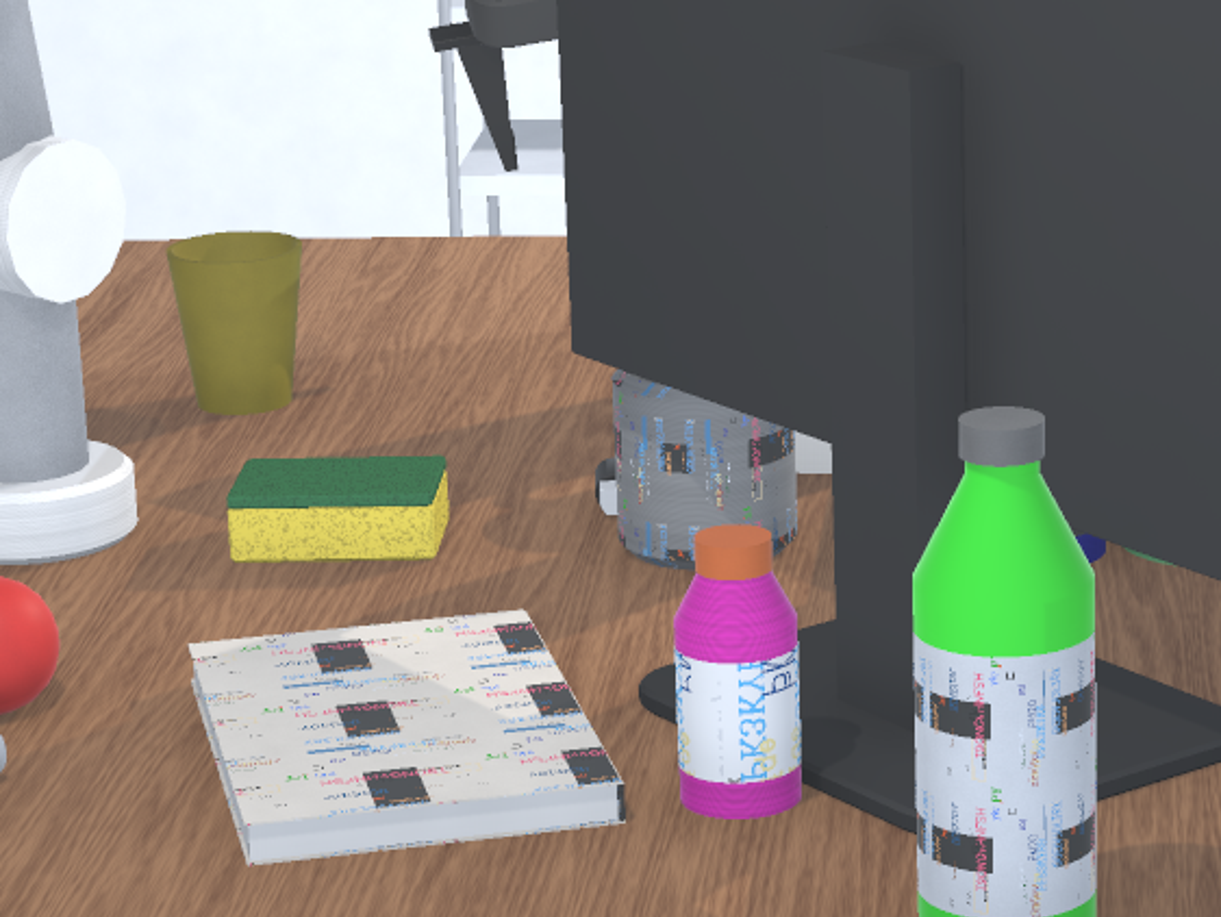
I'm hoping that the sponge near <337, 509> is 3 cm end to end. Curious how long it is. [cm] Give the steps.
Depth ~ 191.6 cm
Edge pixels: (229, 511), (446, 507)
Apparent span = sqrt((446 - 229)**2 + (511 - 507)**2) = 217 px
Focal length ~ 4100 px
Physical span = depth * apparent span / focal length = 191.6 * 217 / 4100 = 10.1 cm
